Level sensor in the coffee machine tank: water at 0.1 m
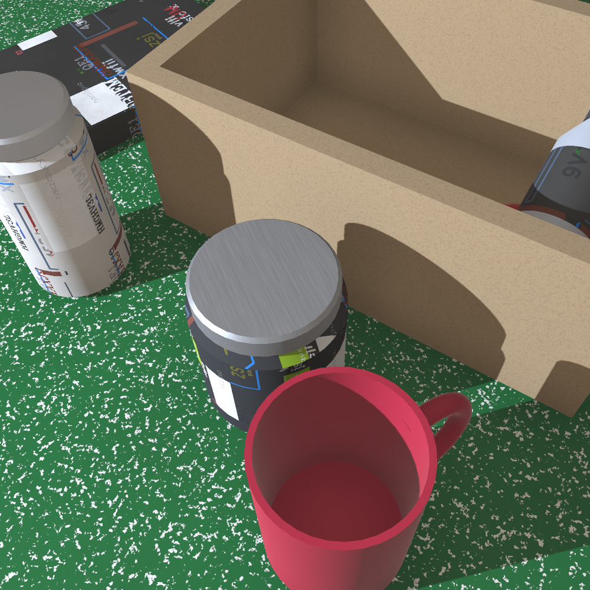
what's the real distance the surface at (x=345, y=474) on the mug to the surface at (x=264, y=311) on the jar 0.112 m.
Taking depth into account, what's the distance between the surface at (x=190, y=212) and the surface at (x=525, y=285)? 0.234 m.
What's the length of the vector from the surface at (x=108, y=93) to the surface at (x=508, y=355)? 0.362 m.
